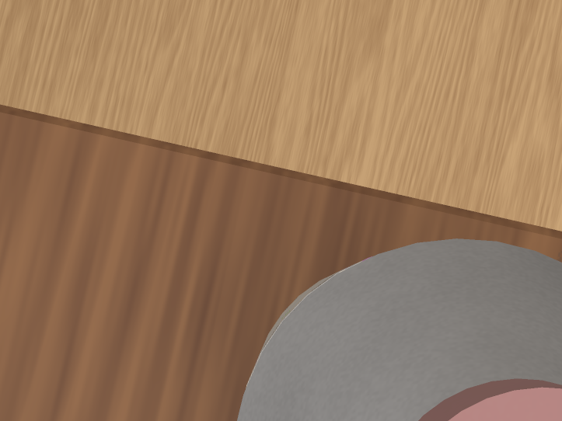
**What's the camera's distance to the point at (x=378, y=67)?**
109.3 centimetres

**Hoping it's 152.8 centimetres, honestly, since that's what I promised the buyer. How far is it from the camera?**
109.3 centimetres

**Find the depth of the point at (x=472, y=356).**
14.7 centimetres

